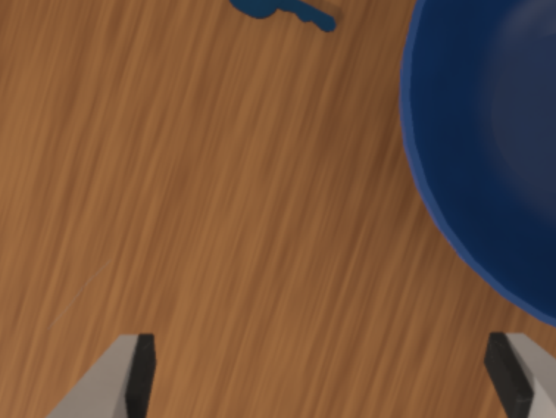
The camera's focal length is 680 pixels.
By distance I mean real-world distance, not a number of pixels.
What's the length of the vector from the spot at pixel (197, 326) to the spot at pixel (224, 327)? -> ~0.013 metres
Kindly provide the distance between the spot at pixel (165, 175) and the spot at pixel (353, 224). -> 0.098 metres or so.
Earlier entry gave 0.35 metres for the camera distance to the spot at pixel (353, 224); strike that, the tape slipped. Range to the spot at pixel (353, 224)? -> Looks like 0.343 metres.
